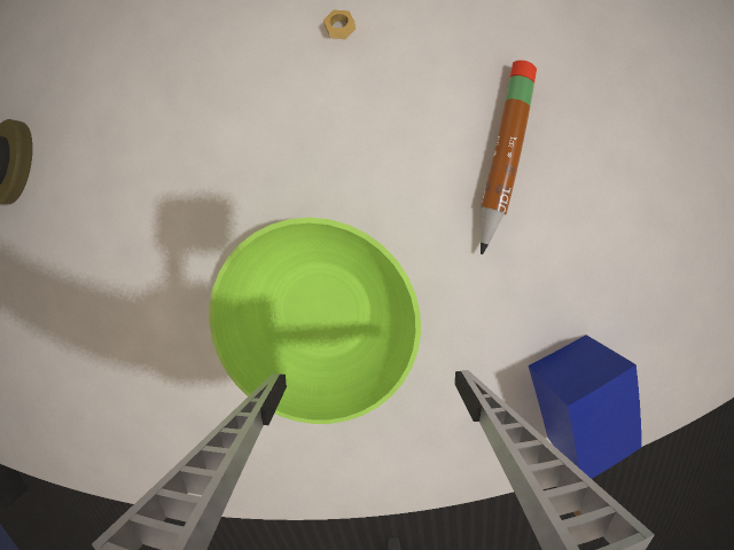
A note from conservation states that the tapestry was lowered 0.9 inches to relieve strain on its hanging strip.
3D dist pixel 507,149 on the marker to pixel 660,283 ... 7.2 inches
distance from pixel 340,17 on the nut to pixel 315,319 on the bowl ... 8.4 inches
